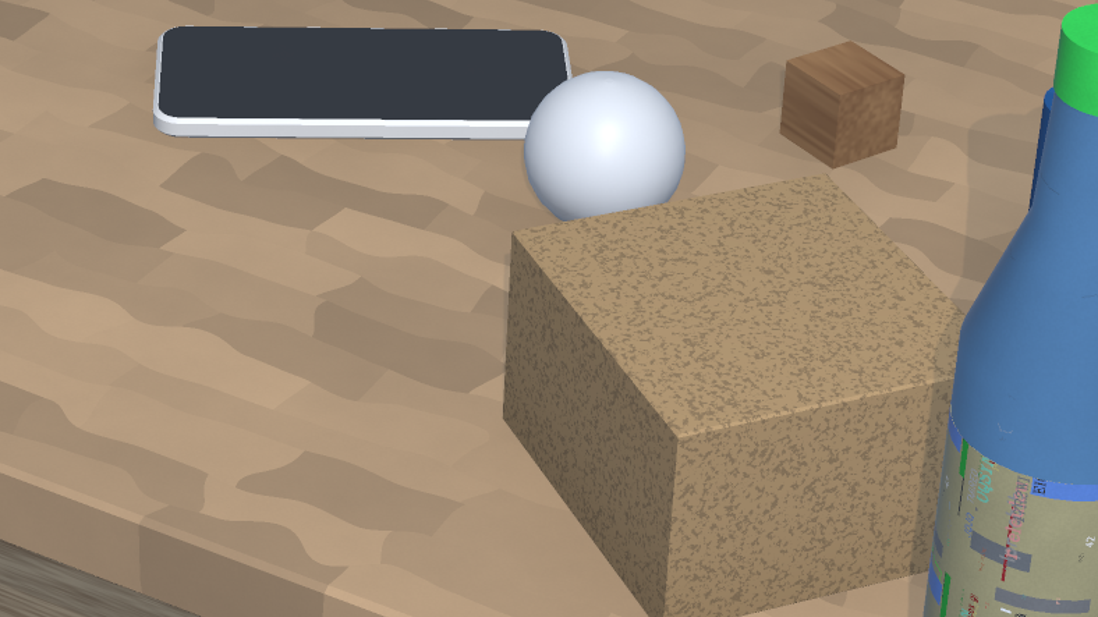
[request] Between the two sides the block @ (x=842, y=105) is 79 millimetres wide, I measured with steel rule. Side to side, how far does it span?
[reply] 79 millimetres
